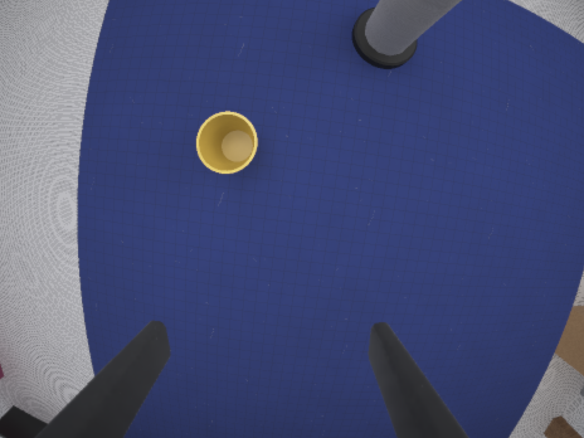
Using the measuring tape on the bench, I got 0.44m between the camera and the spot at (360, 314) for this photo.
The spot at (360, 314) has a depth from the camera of 0.44m.
